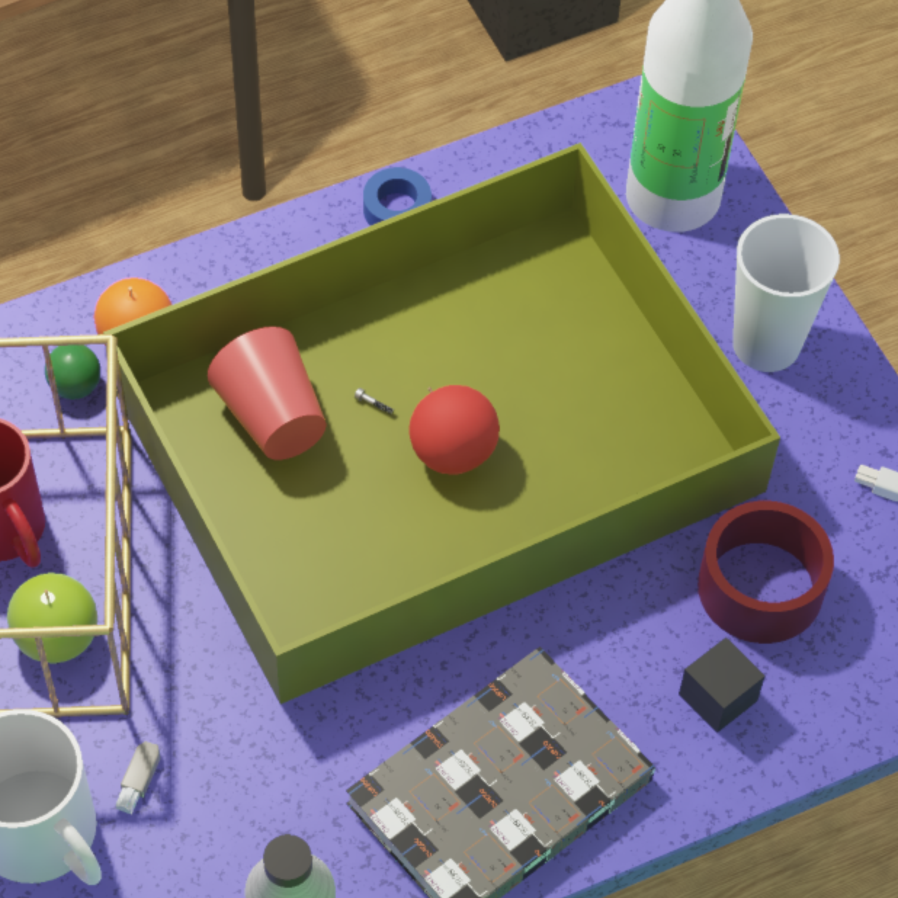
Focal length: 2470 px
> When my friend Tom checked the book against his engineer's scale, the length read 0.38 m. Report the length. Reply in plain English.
It's 0.38 m long.
